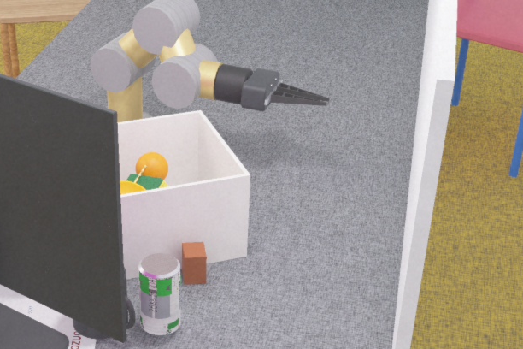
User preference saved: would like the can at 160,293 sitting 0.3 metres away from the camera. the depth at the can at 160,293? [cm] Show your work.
Real size ≈ 13.3 cm
Edges: (159, 253), (159, 335)
Apparent size = 335 - 253 = 82 px
Focal length ≈ 940 px
Depth = focal length × real size / apparent size = 940 × 13.3 / 82 = 152.5 cm
